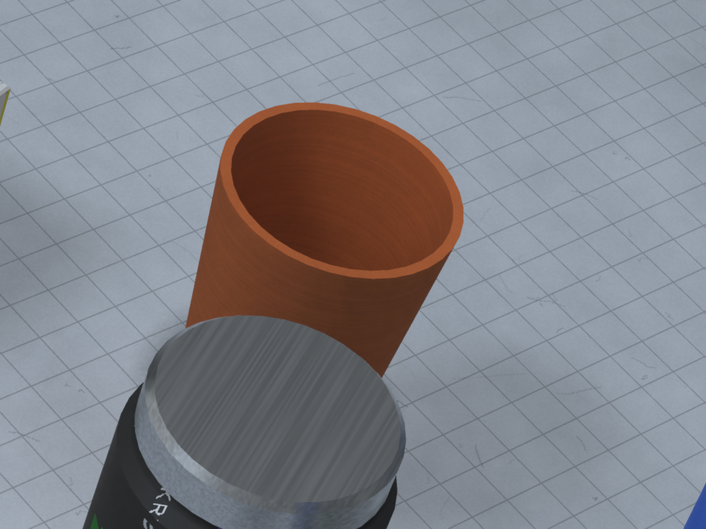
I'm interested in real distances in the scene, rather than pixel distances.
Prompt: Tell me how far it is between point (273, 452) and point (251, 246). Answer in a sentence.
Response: They're about 4.2 inches apart.

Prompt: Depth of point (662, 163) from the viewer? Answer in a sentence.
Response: Point (662, 163) sits about 50 inches away.

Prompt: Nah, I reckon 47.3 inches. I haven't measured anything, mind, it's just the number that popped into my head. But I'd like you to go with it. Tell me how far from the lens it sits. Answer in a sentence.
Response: The depth is 50 inches.

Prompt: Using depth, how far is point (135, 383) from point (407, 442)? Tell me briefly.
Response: Around 3.3 inches.

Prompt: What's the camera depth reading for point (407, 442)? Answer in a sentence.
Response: That's 45 inches.

